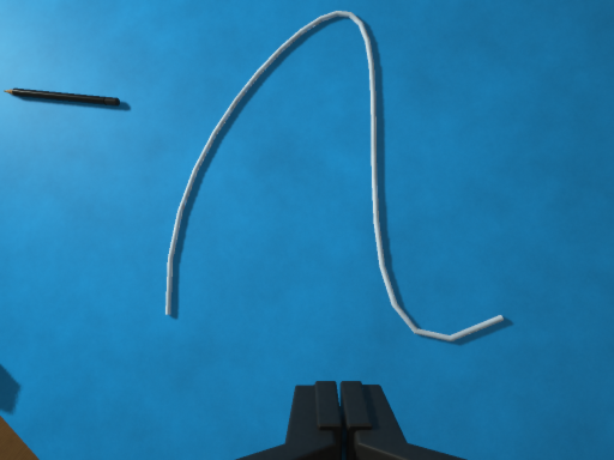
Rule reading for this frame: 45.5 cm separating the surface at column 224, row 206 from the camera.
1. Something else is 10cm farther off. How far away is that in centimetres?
That comes to 55.5cm.
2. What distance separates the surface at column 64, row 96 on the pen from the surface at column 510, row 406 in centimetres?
56.1cm
